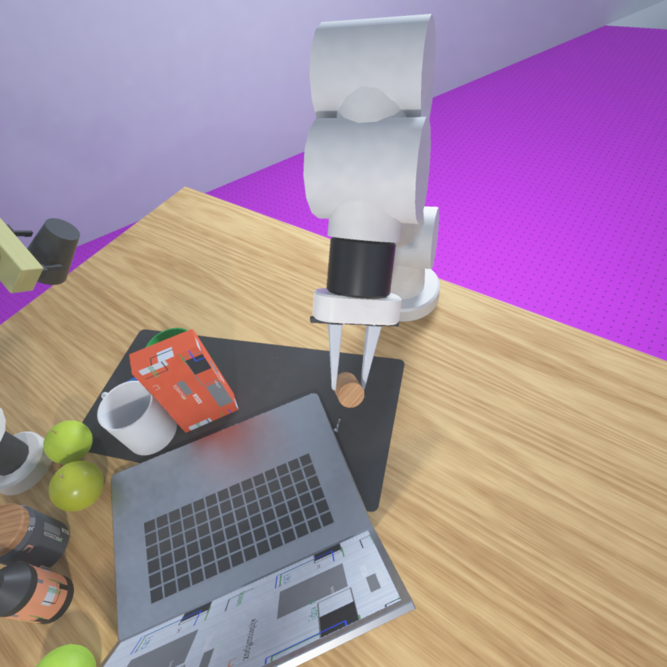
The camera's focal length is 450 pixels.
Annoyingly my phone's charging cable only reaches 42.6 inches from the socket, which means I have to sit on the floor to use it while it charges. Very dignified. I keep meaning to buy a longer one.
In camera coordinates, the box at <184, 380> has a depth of 26.3 inches.
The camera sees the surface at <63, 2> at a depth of 78.9 inches.
